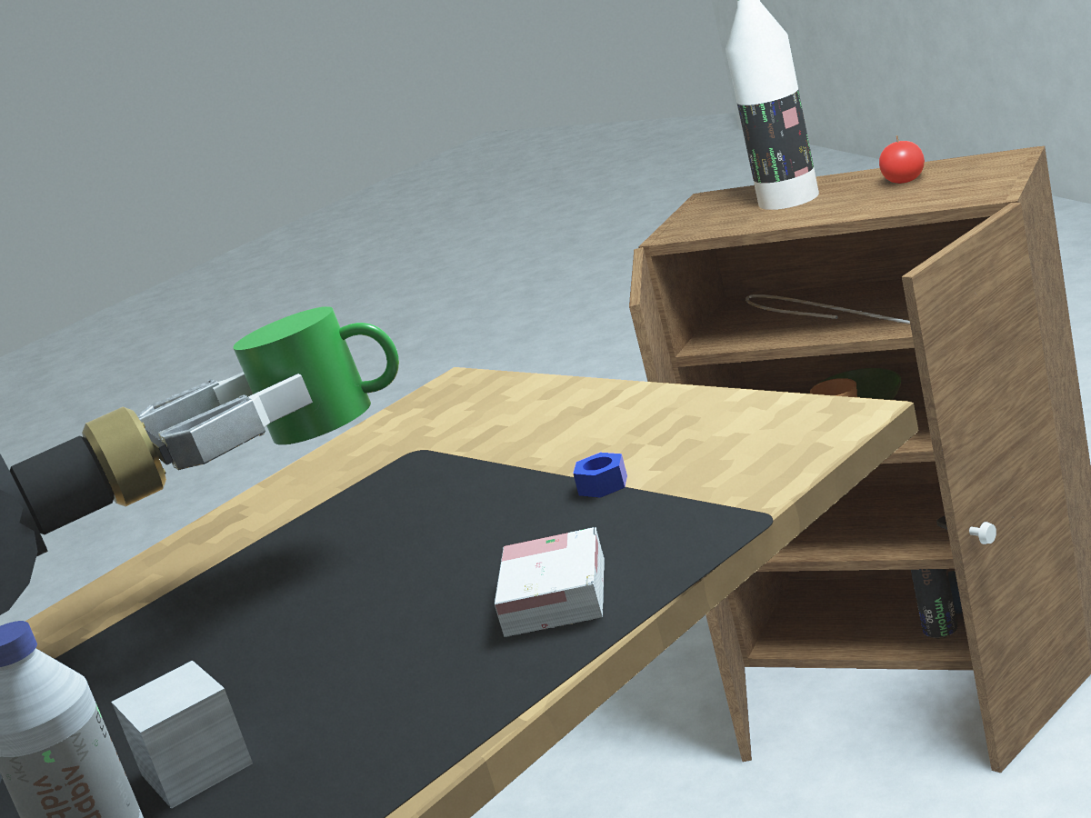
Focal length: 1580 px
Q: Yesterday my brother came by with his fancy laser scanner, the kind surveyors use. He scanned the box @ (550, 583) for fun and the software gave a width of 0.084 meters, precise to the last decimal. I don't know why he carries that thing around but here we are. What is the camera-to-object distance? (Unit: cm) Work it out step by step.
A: Real span ≈ 8.4 cm (from the question)
Endpoints: (496, 592), (603, 571)
Span in the image = sqrt((603 - 496)^2 + (592 - 571)^2) = 109 px
Depth = focal length * real span / span in the image = 1580 * 8.4 / 109 = 121.8 cm
